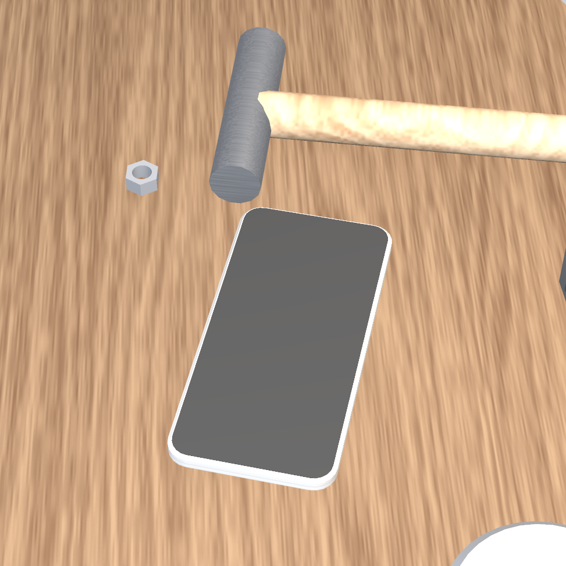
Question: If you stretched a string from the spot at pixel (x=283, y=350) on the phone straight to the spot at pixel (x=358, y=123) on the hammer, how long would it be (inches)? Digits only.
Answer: 5.9

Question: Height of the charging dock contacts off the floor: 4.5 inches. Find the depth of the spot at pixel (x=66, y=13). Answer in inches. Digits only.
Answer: 36.6

